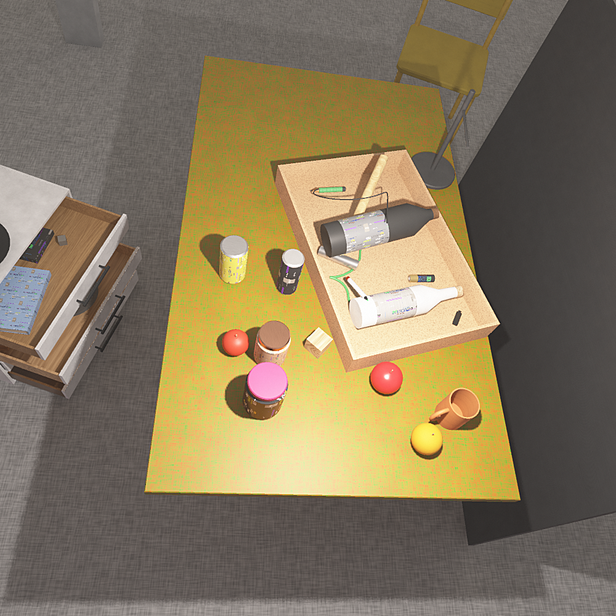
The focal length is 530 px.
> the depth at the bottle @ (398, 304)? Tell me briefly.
Relative to the camera, the bottle @ (398, 304) sits at a depth of 1.28 m.
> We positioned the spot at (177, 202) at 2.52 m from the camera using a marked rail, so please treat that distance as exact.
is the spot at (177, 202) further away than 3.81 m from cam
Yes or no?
no
